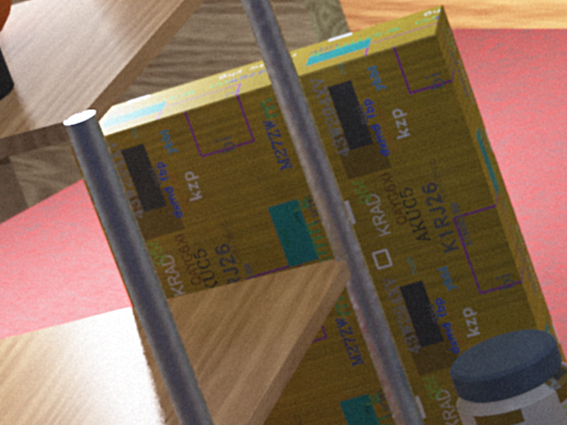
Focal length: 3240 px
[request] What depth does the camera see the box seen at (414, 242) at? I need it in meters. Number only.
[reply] 1.68
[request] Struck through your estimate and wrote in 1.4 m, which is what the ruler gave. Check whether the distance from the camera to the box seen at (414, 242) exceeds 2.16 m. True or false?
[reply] false
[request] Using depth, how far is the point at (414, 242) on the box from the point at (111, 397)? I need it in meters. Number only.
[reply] 0.18
